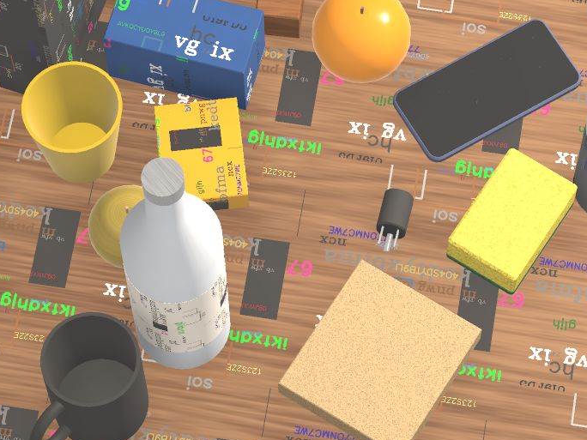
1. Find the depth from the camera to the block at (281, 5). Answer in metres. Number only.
2.17
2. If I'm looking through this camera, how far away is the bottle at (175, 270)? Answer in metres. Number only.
1.9
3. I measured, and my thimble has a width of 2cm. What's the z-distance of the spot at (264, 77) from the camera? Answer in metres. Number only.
2.18
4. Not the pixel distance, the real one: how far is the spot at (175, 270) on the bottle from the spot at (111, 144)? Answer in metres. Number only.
0.22
